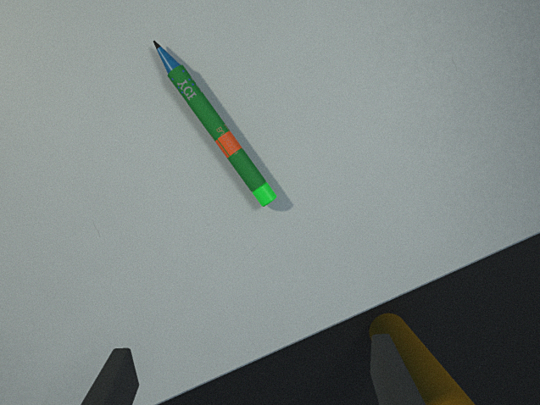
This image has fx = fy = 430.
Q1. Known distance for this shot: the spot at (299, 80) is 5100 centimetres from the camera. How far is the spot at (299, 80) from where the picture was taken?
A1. About 31.3 centimetres, going by the photo. Is 5100 centimetres a typo?

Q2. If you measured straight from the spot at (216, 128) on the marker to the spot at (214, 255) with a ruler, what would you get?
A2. Roughly 9.5 centimetres.

